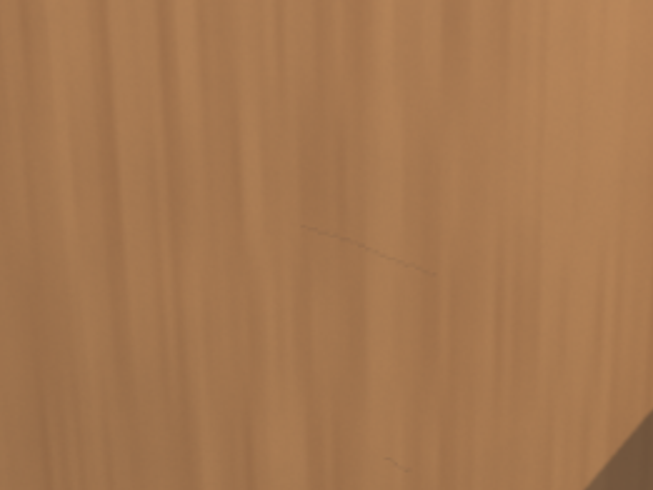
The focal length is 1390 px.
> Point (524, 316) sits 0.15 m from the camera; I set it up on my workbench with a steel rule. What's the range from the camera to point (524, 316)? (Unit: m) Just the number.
0.15
